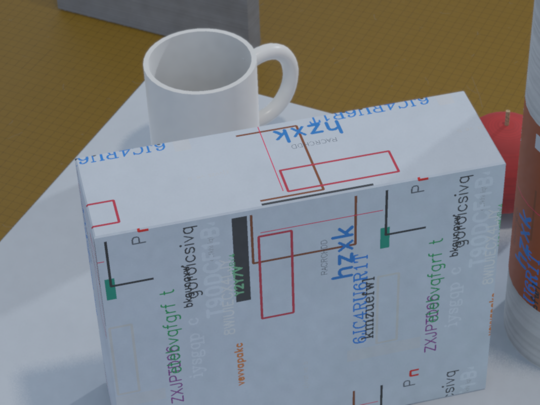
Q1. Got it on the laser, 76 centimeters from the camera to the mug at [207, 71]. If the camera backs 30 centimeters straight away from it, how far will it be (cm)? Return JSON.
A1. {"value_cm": 106}

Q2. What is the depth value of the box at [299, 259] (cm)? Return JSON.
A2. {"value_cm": 57.8}

